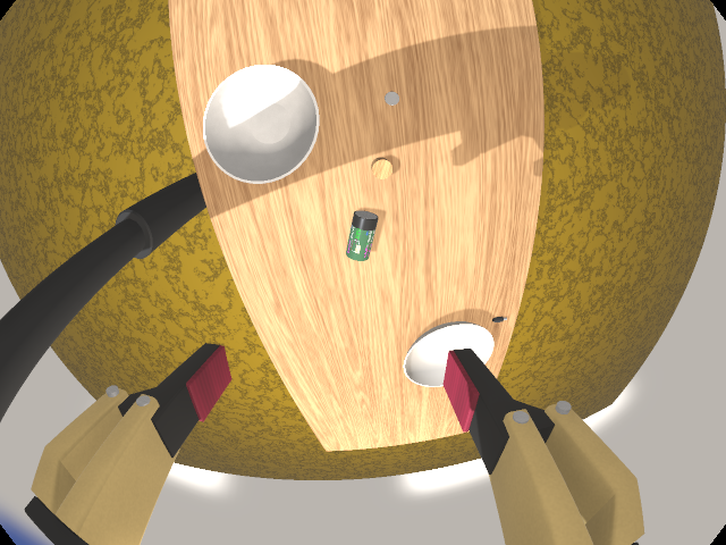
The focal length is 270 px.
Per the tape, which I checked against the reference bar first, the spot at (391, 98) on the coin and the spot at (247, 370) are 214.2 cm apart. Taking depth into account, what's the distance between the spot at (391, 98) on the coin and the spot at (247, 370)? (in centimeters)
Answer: 214.2 cm
